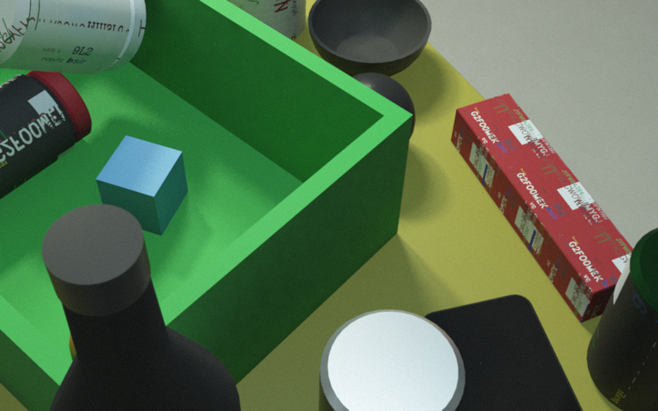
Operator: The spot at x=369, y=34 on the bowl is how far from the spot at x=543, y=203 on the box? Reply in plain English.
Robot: Going straight from the spot at x=543, y=203 on the box to the spot at x=369, y=34 on the bowl covers 0.24 meters.
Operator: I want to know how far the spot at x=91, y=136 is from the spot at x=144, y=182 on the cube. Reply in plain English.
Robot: The segment joining the spot at x=144, y=182 on the cube and the spot at x=91, y=136 has a length of 0.109 meters.
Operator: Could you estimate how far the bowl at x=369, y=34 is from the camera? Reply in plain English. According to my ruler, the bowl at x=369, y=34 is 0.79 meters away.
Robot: The camera is separated from the bowl at x=369, y=34 by 0.79 meters.
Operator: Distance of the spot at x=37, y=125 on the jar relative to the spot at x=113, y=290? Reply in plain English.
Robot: Going straight from the spot at x=37, y=125 on the jar to the spot at x=113, y=290 covers 0.404 meters.
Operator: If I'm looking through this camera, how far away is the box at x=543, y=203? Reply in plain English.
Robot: The scene depth at the box at x=543, y=203 is 0.634 meters.
